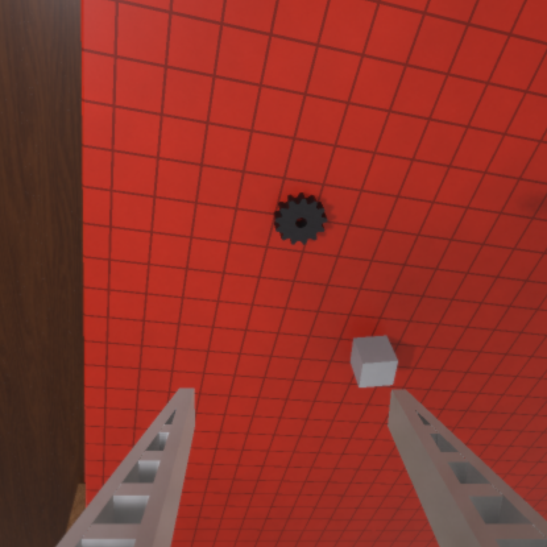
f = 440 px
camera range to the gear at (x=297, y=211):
366 millimeters
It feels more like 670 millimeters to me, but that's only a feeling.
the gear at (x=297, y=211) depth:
366 millimeters
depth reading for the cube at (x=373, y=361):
451 millimeters
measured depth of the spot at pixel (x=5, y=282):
1429 millimeters
